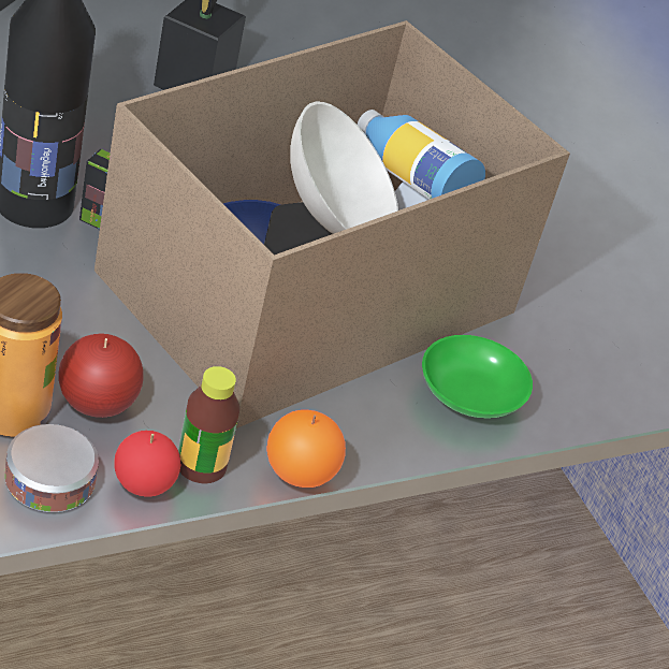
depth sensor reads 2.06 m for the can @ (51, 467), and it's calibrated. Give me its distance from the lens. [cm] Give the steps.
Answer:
Distance from the camera: about 206.0 cm (as stated)
So the depth is 206.0 cm.
